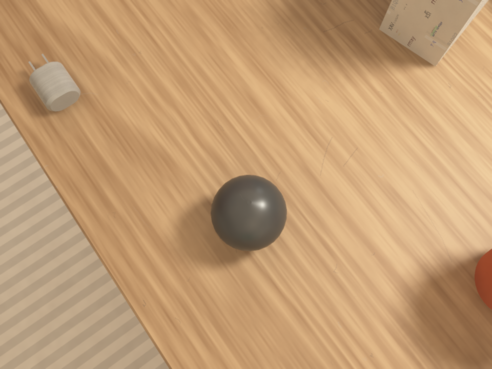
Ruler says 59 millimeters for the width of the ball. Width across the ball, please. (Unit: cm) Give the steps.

True size ≈ 5.9 cm (from the question)
Answer: 5.9 cm
